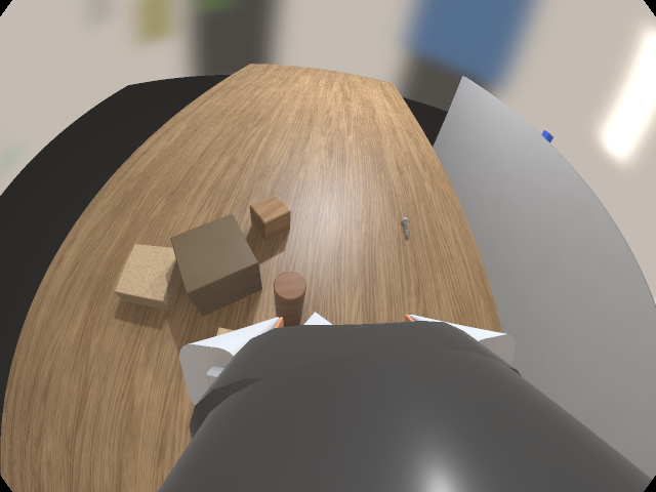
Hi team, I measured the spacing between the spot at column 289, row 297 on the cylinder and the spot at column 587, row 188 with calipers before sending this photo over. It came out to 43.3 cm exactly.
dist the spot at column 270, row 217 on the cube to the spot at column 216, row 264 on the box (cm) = 5.8
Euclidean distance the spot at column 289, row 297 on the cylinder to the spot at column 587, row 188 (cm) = 43.3
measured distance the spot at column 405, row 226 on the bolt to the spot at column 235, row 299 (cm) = 16.1
